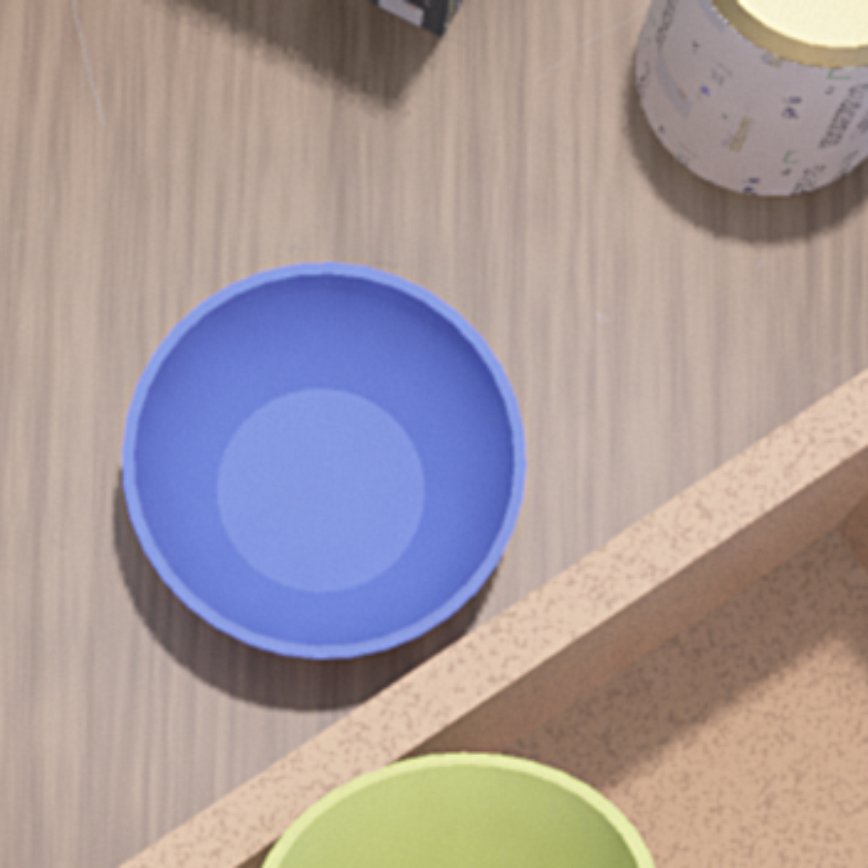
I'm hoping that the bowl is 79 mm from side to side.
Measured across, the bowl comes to 104 mm.
